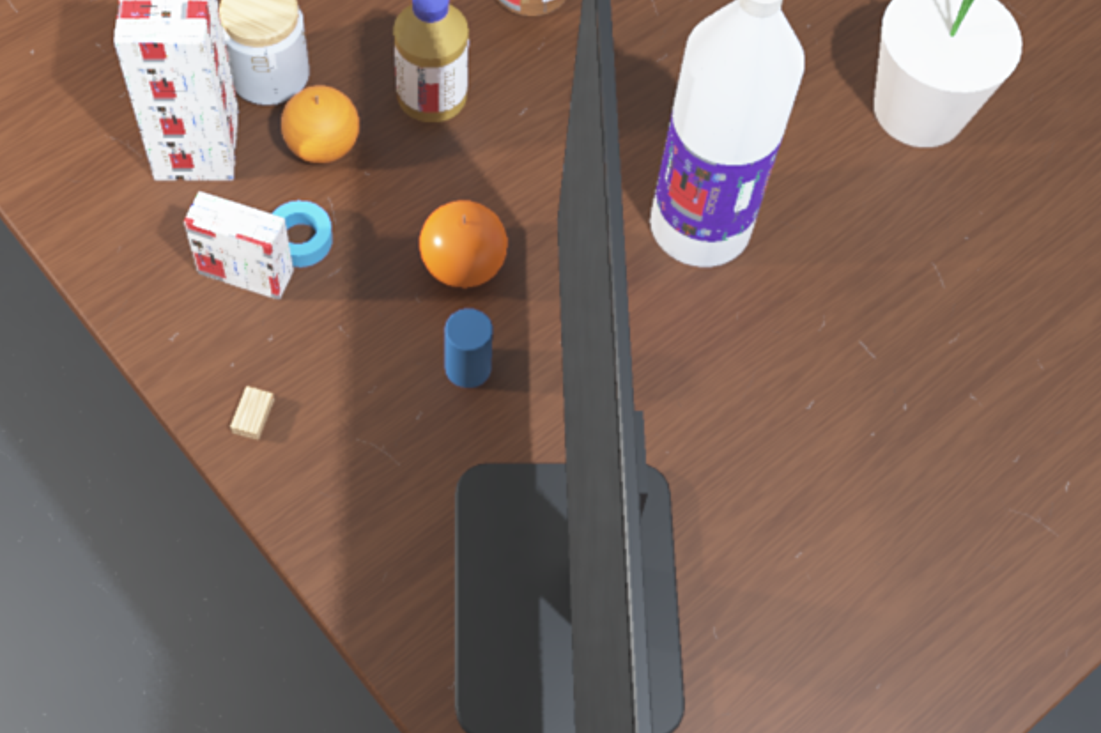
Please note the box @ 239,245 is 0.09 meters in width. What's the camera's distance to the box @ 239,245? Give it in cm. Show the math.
True size = 9.0 cm (from the question)
Edge pixels: (186, 228), (290, 262)
Size in the image = √((290 - 186)² + (262 - 228)²) = 109 px
Focal length ≈ 1590 px
Depth = focal length × true size / size in the image = 1590 × 9.0 / 109 = 131.3 cm
